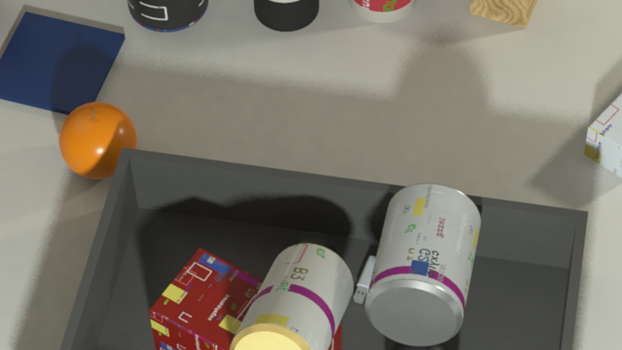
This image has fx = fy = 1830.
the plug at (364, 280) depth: 1.5 m
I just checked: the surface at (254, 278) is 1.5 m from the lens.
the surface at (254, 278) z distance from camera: 1.5 m
